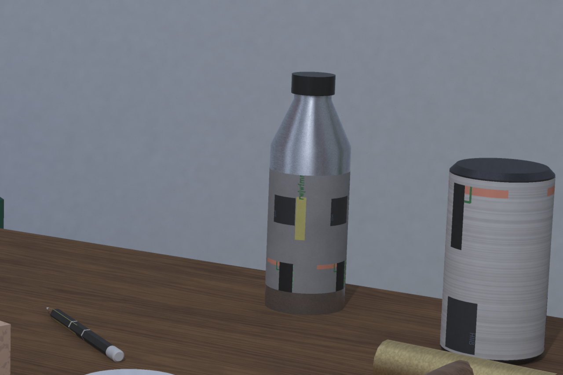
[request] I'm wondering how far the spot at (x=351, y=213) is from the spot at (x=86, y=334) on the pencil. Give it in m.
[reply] 2.631 m
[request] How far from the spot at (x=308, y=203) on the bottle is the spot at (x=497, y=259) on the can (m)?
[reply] 0.162 m
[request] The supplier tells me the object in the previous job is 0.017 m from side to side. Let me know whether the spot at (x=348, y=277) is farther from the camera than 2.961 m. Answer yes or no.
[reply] yes
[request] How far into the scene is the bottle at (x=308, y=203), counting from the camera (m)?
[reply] 1.195 m
